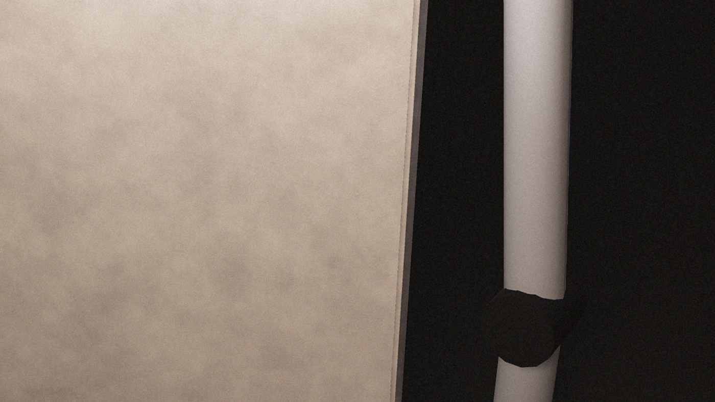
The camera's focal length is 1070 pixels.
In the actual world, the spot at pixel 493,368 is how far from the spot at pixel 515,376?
Around 22.4 cm.
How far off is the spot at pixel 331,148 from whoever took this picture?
Around 93.8 cm.
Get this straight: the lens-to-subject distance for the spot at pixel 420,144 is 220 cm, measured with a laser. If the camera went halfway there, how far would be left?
110 cm.
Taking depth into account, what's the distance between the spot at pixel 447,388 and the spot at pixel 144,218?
Around 62.2 cm.
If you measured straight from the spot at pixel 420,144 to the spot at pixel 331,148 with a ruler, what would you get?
Around 125.8 cm.
